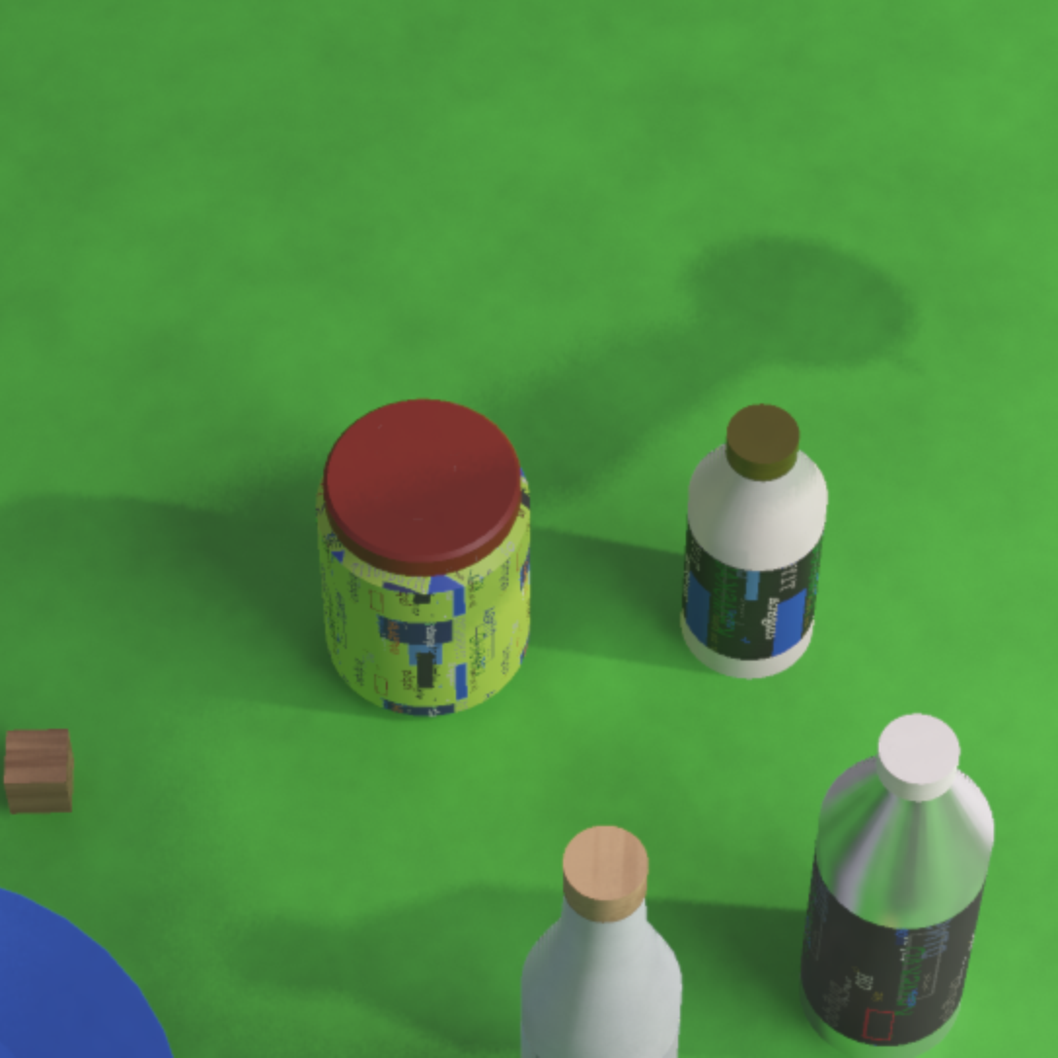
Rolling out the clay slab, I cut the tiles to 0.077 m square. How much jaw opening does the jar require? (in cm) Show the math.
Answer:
Depth ≈ 161.8 cm
Edge pixels: (320, 558), (529, 558)
Apparent size = 529 − 320 = 209 px
Focal length ≈ 3910 px
Real size = depth × apparent size ÷ focal length = 161.8 × 209 ÷ 3910 = 8.6 cm
